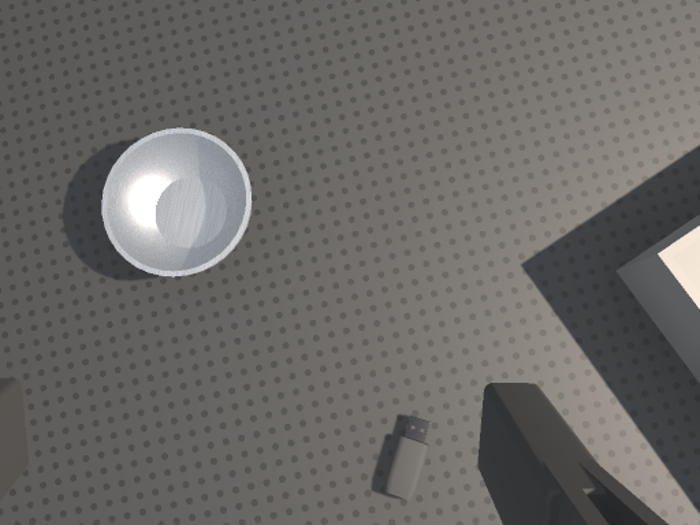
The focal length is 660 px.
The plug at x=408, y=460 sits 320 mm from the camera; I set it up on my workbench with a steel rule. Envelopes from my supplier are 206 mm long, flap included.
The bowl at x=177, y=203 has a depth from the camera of 352 mm.
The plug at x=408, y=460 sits 320 mm from the camera.
